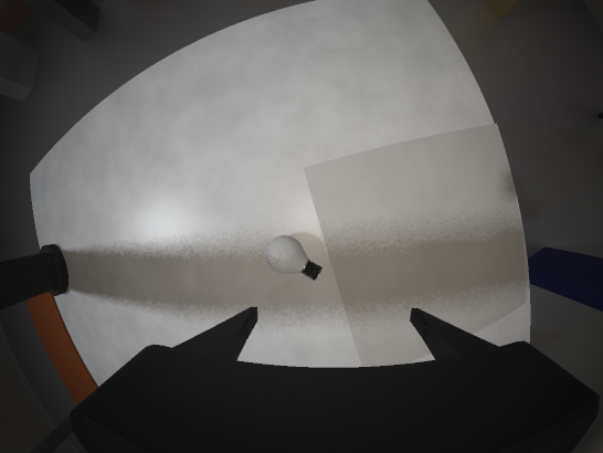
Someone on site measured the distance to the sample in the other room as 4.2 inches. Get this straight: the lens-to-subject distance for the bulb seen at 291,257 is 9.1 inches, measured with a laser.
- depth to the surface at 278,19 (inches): 9.7
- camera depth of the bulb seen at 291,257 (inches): 9.1
